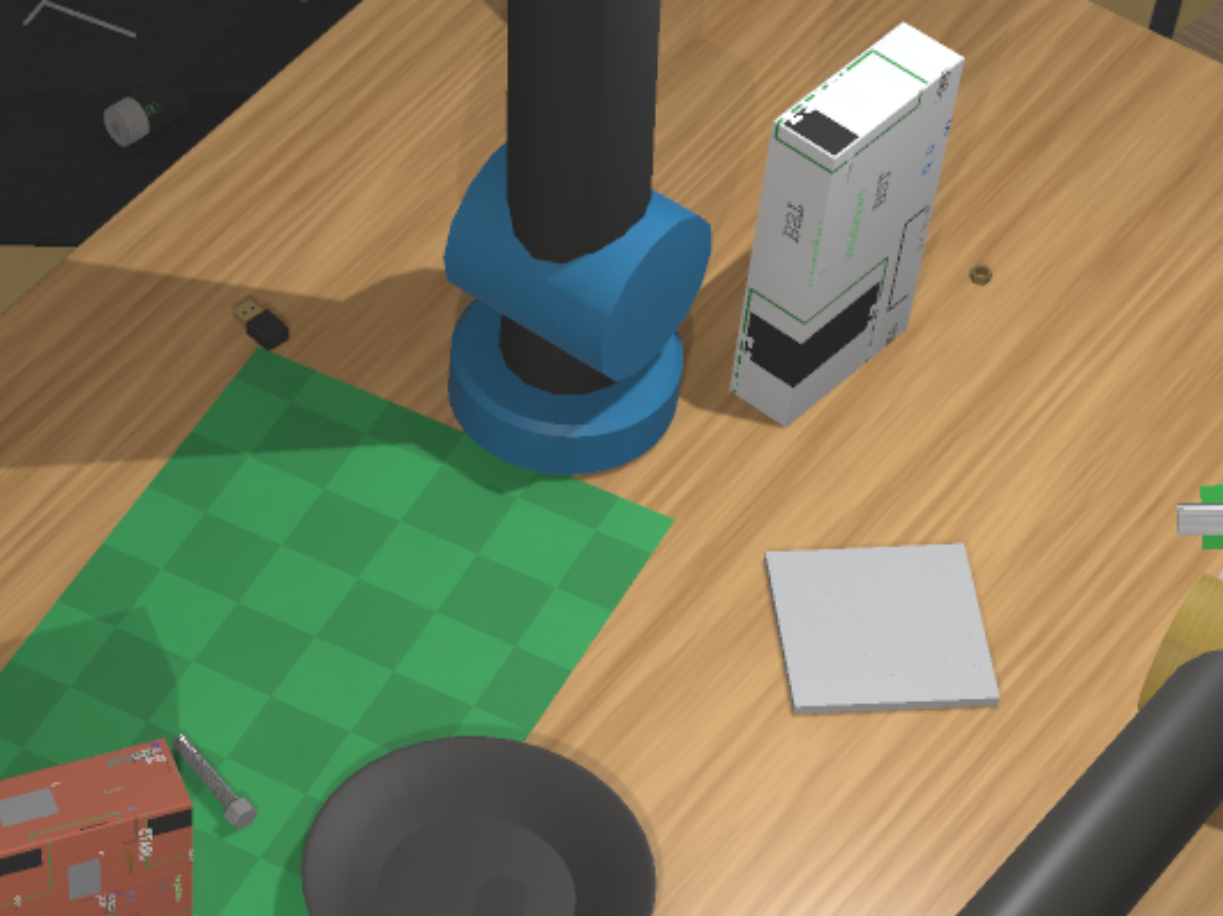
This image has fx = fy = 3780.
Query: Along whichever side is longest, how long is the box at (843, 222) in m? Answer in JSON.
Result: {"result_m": 0.2}
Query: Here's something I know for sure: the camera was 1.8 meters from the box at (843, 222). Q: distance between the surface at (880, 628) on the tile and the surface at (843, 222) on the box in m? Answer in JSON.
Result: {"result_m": 0.2}
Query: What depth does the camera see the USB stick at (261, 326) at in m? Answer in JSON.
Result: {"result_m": 1.9}
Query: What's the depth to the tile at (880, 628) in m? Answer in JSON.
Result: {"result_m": 1.8}
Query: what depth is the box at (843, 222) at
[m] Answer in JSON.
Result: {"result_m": 1.8}
